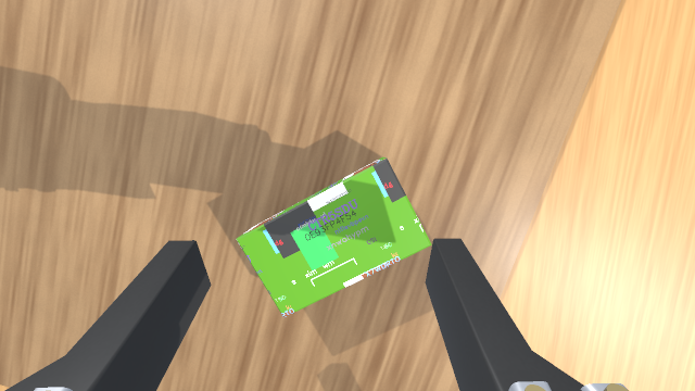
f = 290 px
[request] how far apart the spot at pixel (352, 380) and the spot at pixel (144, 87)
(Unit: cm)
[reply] 18.7 centimetres.
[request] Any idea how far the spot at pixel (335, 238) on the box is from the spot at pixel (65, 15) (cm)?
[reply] 16.6 centimetres.
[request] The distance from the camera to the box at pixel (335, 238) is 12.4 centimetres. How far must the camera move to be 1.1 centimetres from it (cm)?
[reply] 11.3 centimetres.
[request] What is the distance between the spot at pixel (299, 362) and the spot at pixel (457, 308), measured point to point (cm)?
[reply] 11.9 centimetres.
